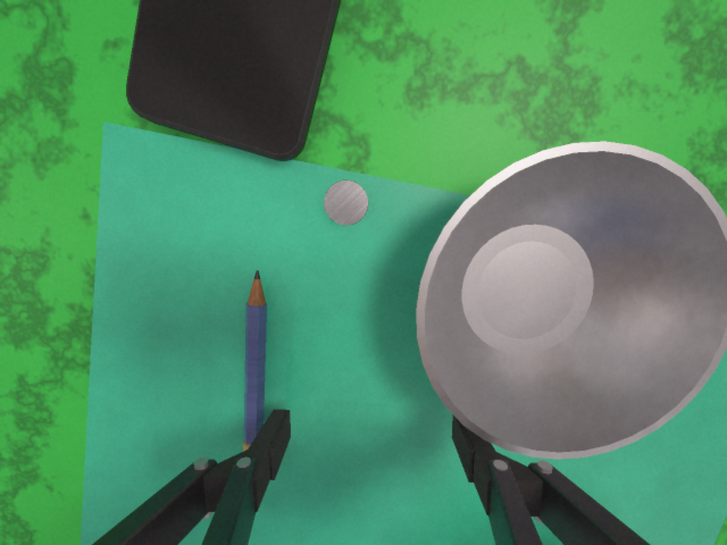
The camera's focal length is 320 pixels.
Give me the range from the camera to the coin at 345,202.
About 14.4 cm.
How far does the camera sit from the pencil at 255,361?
About 14.8 cm.
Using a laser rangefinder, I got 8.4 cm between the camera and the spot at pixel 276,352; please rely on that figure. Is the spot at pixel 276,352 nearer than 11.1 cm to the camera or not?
Yes.
